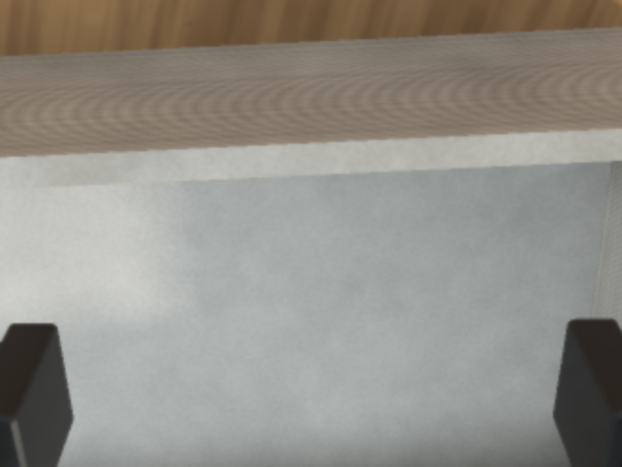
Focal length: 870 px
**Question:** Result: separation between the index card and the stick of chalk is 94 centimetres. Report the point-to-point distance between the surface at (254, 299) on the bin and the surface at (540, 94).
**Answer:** 8.4 centimetres

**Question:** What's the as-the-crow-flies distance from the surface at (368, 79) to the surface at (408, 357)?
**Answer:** 8 centimetres

